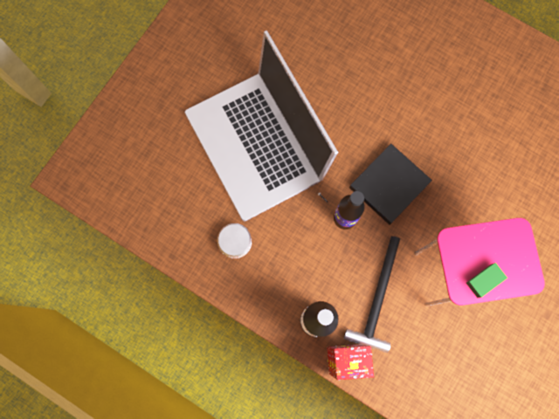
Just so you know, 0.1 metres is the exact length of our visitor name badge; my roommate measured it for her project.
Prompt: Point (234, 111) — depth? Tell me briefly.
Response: 1.56 metres or so.

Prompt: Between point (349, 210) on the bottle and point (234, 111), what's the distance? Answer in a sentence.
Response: I get 0.44 metres.

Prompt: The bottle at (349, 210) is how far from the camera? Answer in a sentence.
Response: The depth is 1.35 metres.

